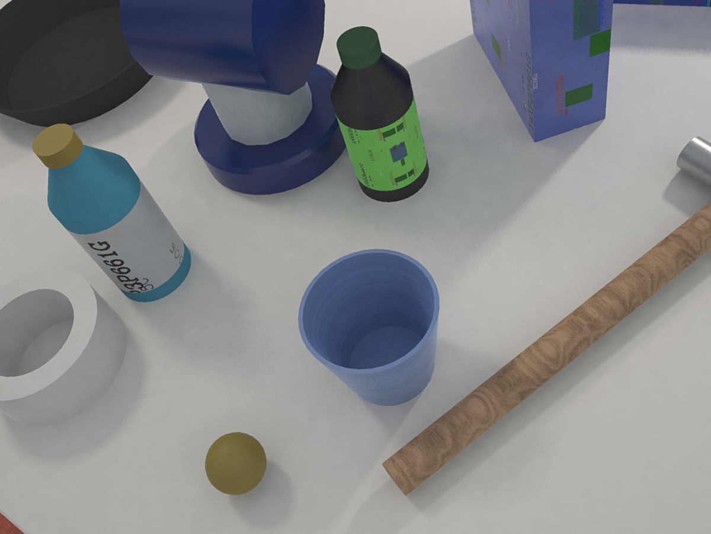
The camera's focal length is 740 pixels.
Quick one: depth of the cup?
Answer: Approximately 21.4in
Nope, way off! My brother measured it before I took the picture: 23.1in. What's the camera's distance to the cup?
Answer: 23.1in
